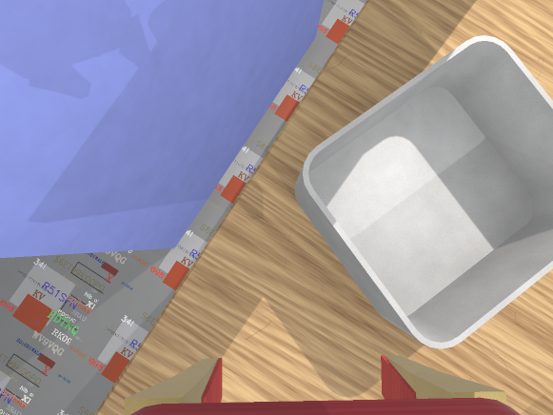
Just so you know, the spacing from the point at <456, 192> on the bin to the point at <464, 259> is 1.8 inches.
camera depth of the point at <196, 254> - 43.7 inches
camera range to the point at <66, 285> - 42.9 inches
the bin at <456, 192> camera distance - 8.3 inches
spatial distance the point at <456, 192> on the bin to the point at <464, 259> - 1.8 inches
